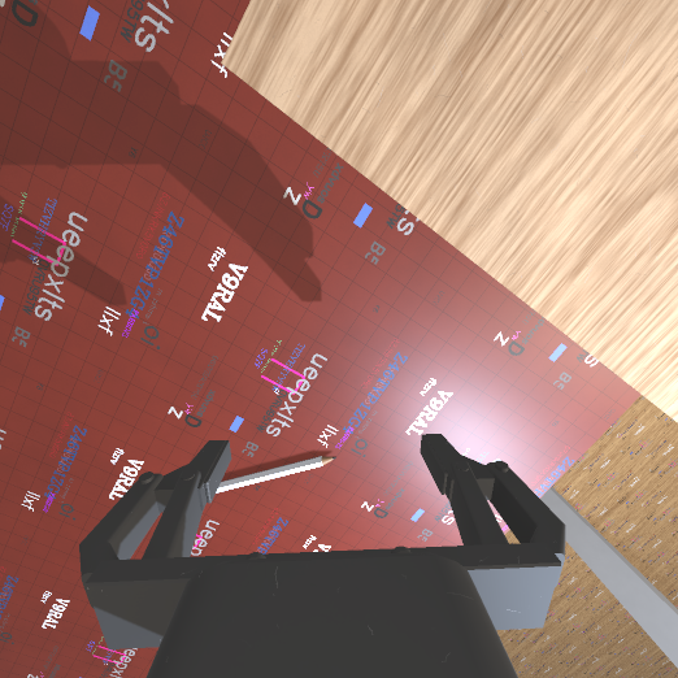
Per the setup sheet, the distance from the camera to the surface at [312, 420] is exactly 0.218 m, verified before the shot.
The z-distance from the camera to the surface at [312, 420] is 0.218 m.
